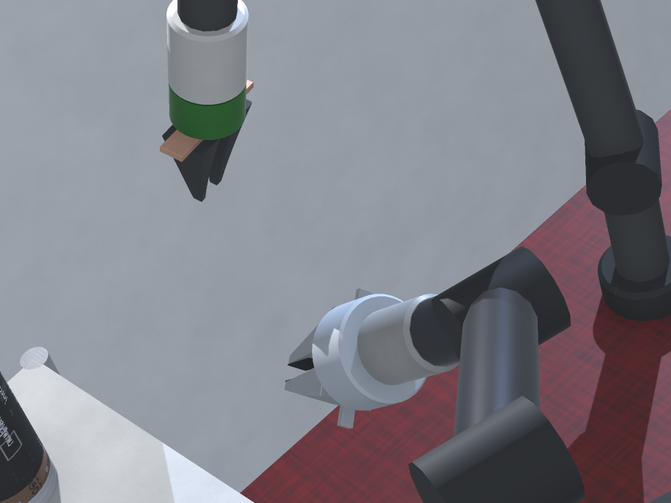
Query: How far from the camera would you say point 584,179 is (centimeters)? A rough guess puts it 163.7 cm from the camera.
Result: 217.6 cm
